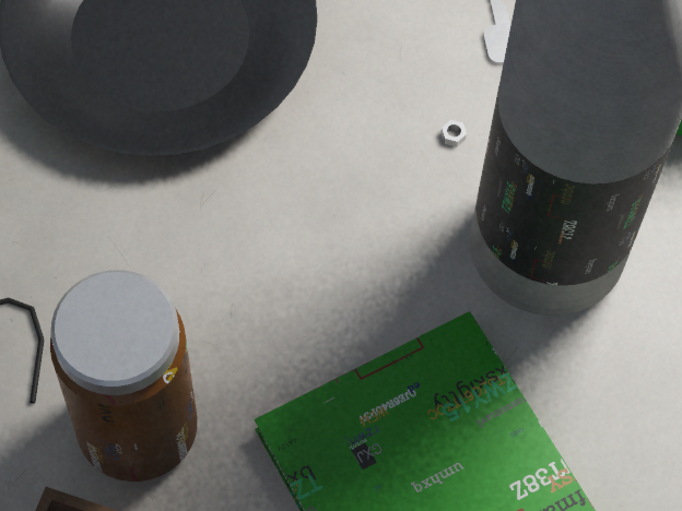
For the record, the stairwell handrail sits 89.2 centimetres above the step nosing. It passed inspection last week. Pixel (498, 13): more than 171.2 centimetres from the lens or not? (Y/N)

N

